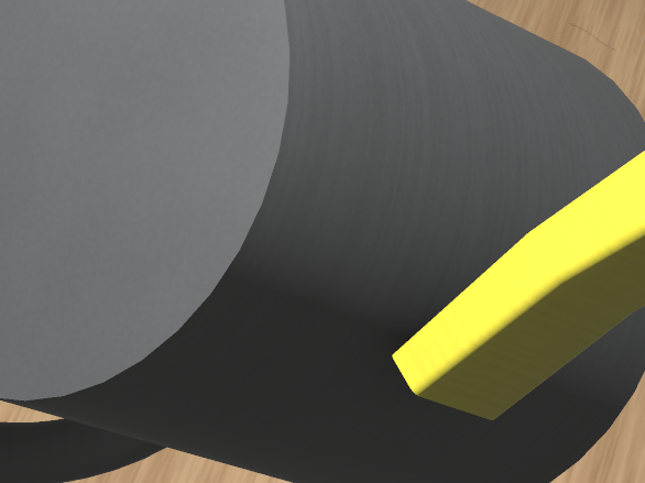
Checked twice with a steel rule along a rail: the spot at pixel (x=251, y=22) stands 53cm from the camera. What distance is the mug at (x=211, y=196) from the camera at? 52.7cm from the camera.
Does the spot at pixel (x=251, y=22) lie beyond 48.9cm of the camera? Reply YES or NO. YES.
